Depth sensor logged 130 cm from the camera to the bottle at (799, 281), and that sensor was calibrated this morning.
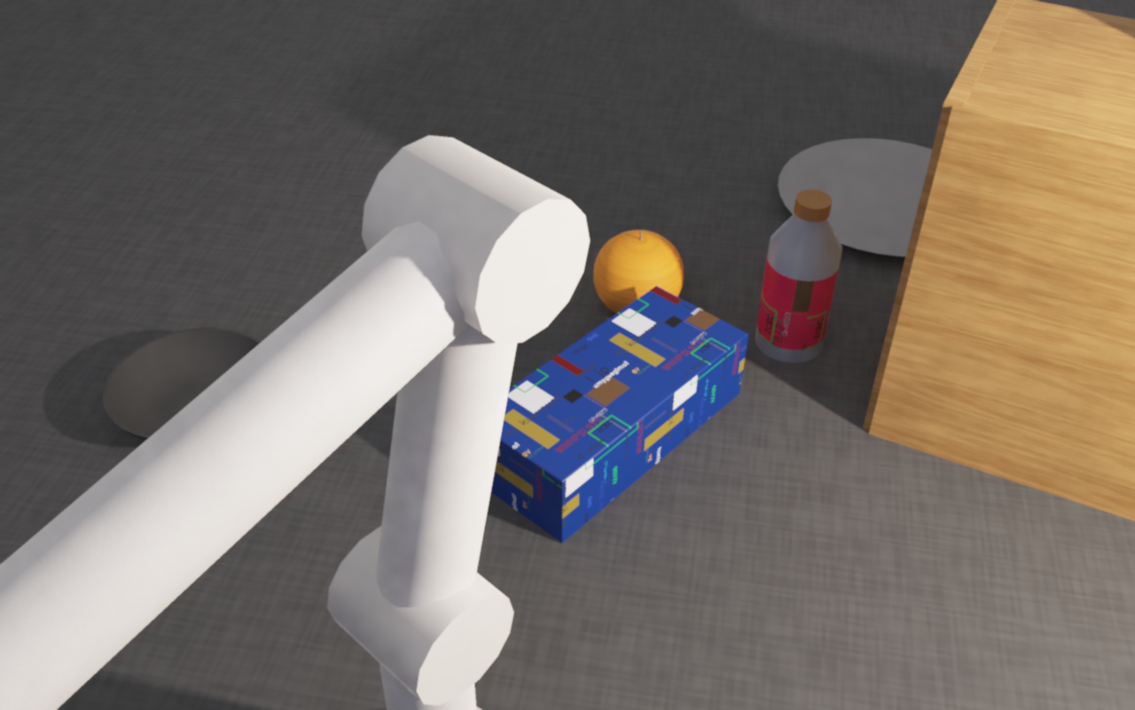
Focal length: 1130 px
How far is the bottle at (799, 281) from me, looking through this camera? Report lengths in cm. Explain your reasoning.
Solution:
Depth = 130.0 cm (from the question)
There's nothing to calculate: the depth is 130.0 cm.
